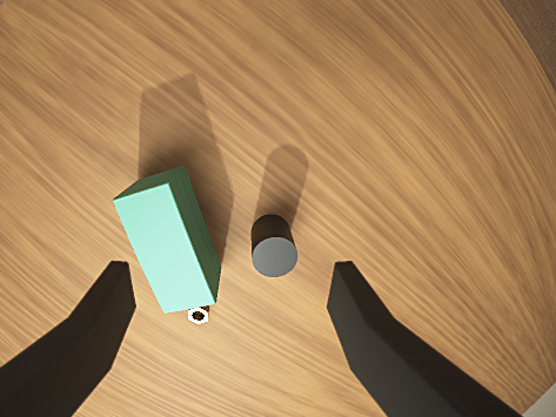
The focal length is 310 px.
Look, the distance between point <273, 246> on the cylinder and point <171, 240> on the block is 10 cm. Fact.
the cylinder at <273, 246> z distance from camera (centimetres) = 31
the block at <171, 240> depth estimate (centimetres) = 28
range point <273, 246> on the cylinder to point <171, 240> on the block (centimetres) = 10
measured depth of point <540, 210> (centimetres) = 42
